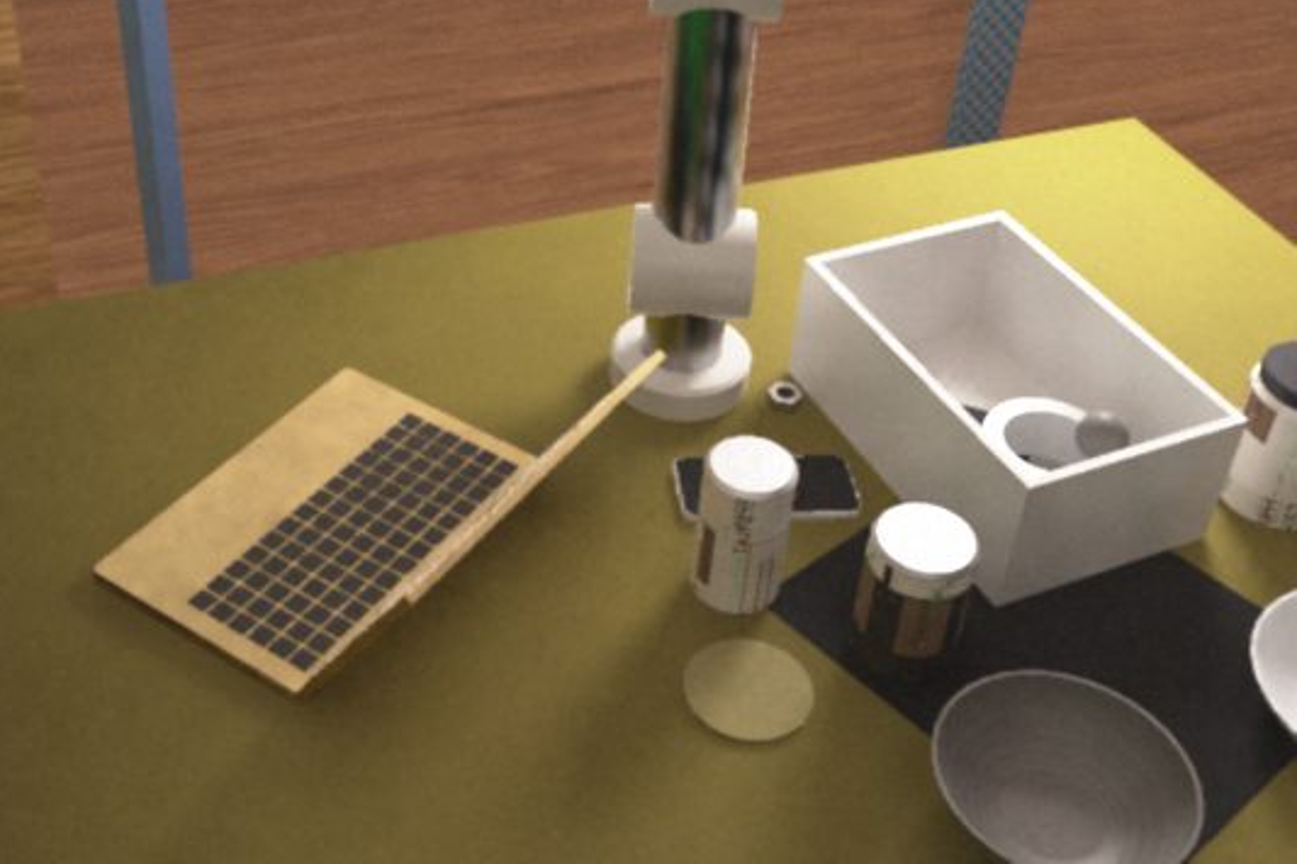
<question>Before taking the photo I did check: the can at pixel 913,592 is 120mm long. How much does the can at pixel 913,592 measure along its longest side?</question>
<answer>120mm.</answer>
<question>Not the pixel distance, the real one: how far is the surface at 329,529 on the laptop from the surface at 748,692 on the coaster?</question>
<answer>It comes to 326mm.</answer>
